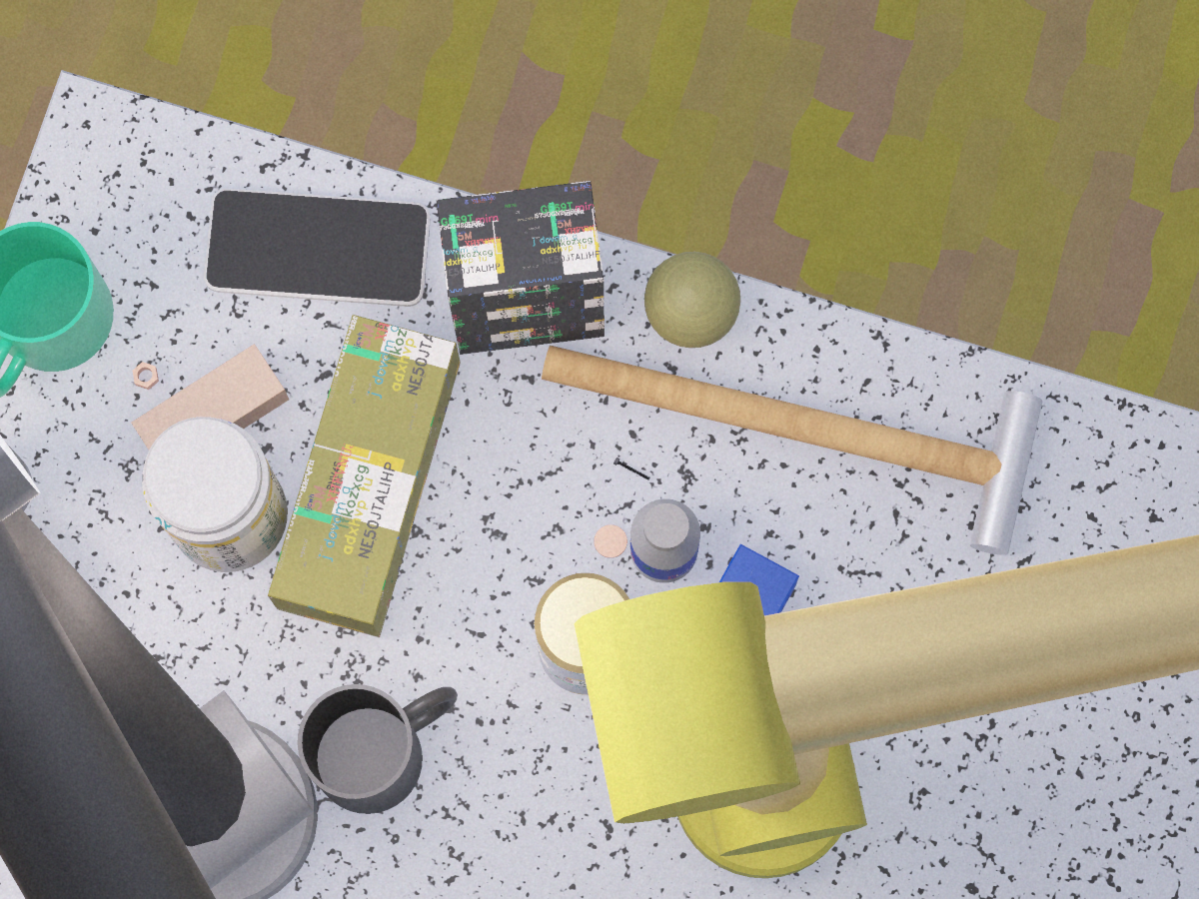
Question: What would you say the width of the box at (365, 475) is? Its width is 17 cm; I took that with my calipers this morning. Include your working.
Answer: Real span = 17.0 cm (from the question)
Answer: 17.0 cm
